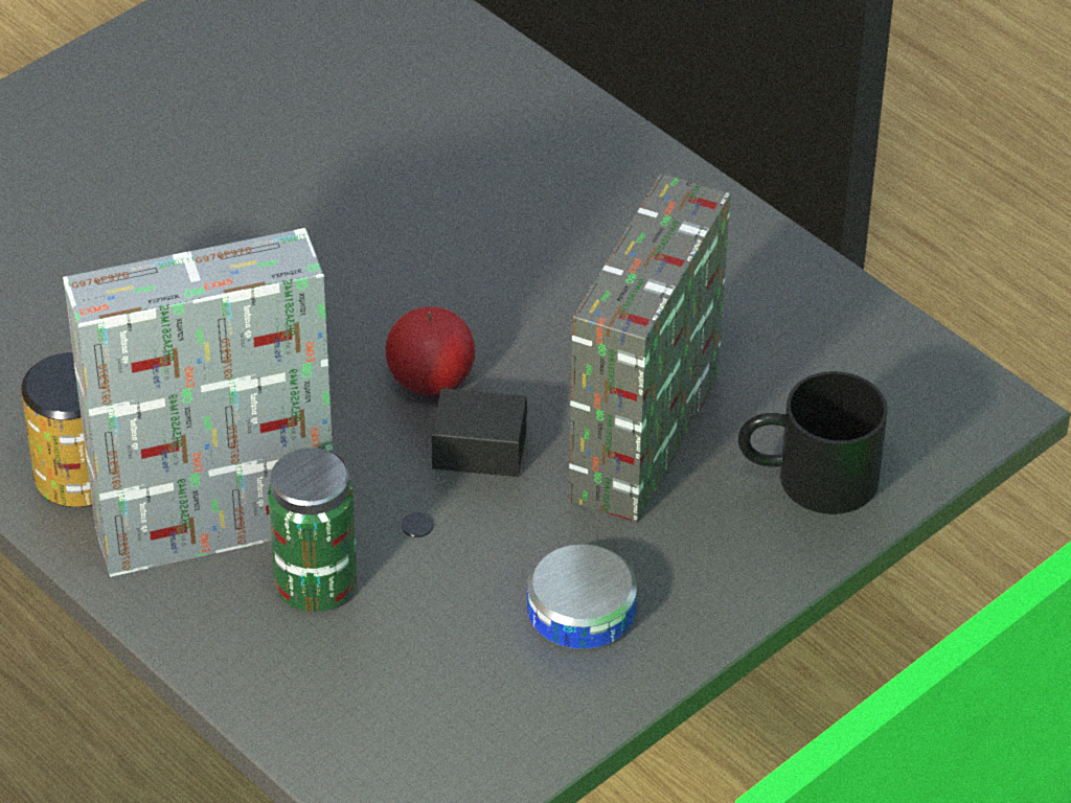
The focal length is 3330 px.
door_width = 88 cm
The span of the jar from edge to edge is 6 cm.
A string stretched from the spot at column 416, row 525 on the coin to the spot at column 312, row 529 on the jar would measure 16 cm.
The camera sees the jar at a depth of 253 cm.
